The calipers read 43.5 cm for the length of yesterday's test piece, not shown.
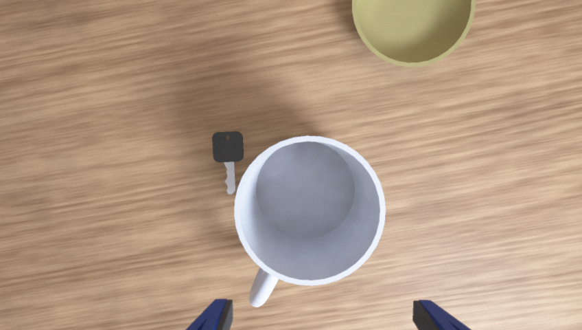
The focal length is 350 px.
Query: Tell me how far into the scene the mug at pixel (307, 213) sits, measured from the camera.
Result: The mug at pixel (307, 213) is at a depth of 28.1 cm.
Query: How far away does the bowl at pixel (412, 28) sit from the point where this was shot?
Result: The range from the camera to the bowl at pixel (412, 28) is 26.9 cm.
